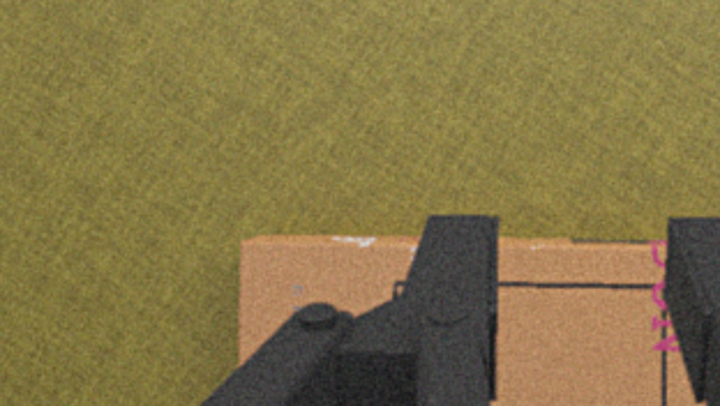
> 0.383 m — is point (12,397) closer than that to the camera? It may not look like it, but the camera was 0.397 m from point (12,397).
no
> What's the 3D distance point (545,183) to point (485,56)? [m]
roughly 0.051 m
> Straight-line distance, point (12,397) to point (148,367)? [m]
roughly 0.052 m
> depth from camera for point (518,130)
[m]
roughly 0.357 m
